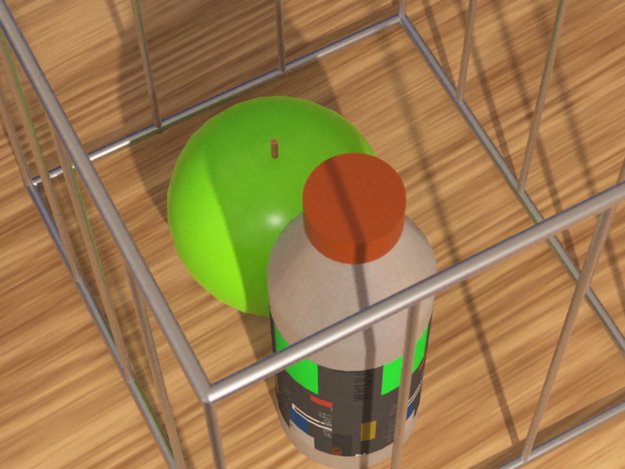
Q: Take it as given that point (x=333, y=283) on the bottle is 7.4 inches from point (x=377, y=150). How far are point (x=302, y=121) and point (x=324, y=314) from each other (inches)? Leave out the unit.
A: 4.4
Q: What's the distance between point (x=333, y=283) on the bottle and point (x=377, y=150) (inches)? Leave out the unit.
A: 7.4
